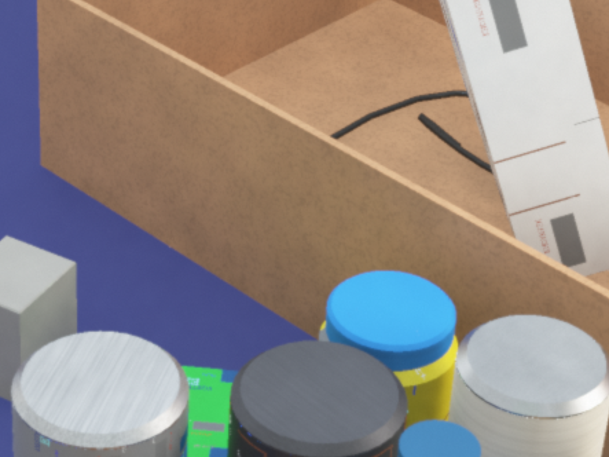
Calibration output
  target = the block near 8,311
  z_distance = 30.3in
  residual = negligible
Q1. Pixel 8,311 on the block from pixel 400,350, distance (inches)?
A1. A straight line from pixel 8,311 on the block to pixel 400,350 would be 6.2in long.

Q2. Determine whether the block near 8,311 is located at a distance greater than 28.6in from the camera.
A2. yes

